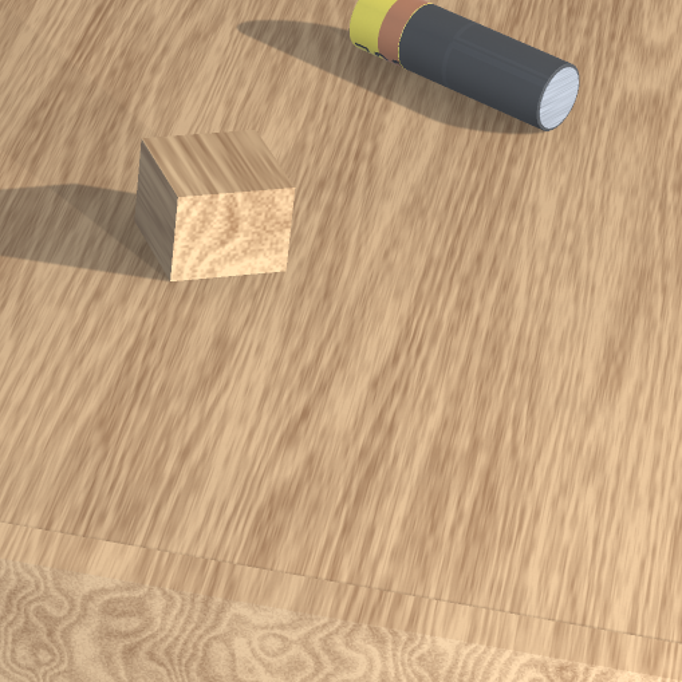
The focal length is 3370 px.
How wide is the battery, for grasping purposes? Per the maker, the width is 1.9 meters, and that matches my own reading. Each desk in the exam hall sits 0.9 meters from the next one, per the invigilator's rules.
I think there's been a mix-up: it looks like 0.02 meters, not 1.9 meters.
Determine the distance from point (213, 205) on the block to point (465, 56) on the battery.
0.134 meters
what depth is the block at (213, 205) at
0.874 meters
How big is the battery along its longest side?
0.073 meters
